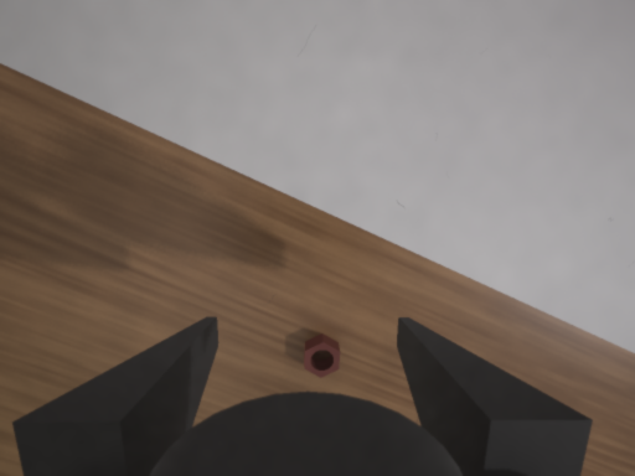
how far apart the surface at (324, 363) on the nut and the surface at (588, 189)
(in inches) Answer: Approx. 6.8 in
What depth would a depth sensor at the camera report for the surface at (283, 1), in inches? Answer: Approx. 6.8 in
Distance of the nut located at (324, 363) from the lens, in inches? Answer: Approx. 8.5 in
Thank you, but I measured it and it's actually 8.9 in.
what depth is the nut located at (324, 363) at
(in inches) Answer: 8.9 in
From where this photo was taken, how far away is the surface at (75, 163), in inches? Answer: Approx. 7.6 in
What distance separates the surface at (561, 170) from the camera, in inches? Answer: Approx. 8.2 in
